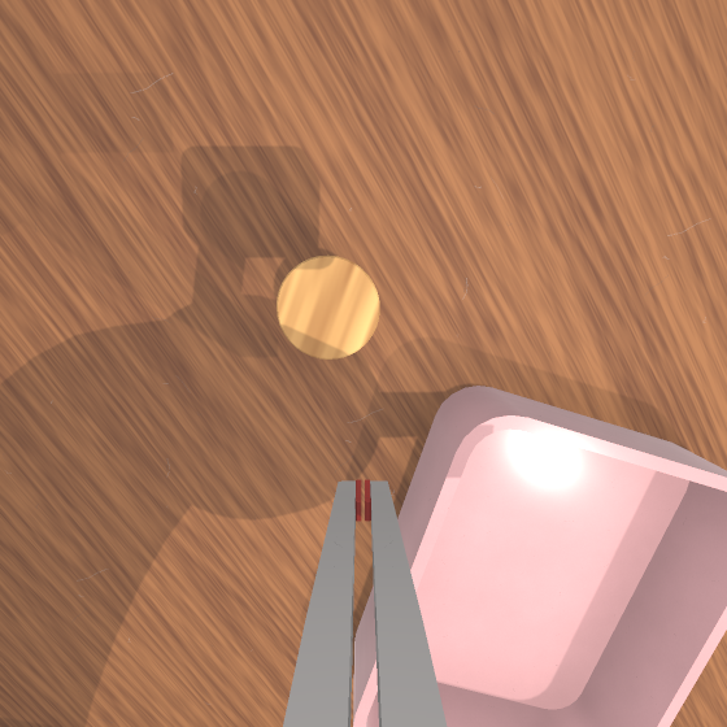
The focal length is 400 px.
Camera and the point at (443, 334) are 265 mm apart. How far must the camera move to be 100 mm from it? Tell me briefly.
That comes to 165 mm.

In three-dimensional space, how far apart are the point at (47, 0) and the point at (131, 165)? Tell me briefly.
I get 92 mm.

